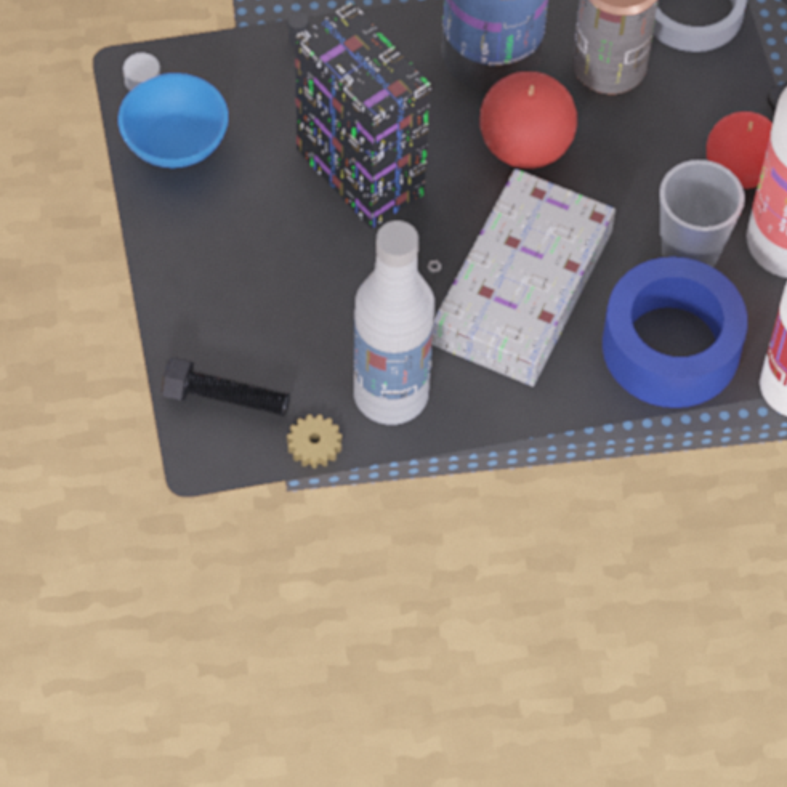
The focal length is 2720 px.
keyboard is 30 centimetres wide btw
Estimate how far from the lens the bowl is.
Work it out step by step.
Real size ≈ 9.0 cm
Edges: (119, 120), (226, 120)
Apparent size = 226 − 119 = 107 px
Distance = focal length × real size ÷ apparent size = 2720 × 9.0 ÷ 107 = 228.8 cm
